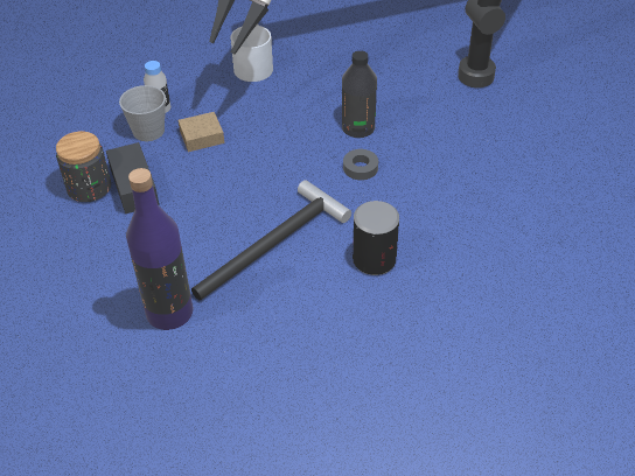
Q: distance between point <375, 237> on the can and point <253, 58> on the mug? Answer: 0.58m
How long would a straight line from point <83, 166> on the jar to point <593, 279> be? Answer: 0.89m
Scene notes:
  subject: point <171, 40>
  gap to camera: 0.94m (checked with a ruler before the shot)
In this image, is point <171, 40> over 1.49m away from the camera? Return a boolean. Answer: false
